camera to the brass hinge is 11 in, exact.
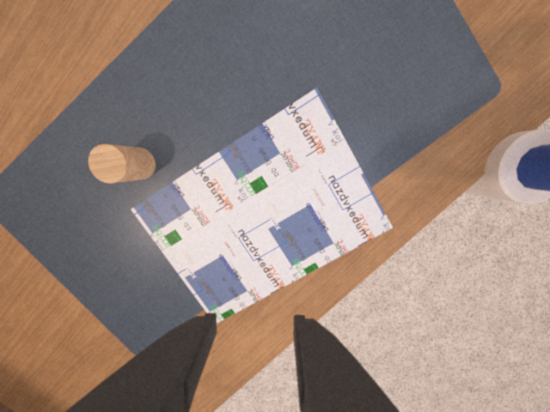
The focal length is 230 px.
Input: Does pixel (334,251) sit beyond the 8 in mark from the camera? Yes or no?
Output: yes
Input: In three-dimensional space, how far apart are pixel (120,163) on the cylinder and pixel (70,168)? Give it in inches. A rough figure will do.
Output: roughly 5 in
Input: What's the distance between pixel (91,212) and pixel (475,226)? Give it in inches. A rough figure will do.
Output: roughly 51 in
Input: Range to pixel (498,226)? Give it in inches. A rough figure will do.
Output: roughly 38 in
